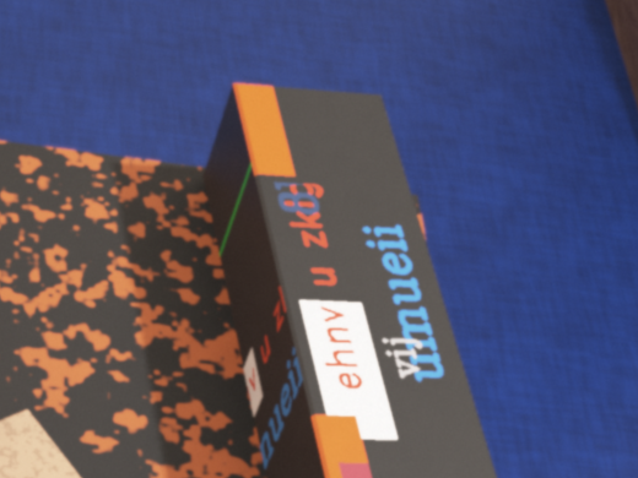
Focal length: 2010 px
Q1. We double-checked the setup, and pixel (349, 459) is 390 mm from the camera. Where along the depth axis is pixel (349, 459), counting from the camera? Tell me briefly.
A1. Pixel (349, 459) sits 390 mm from the camera.

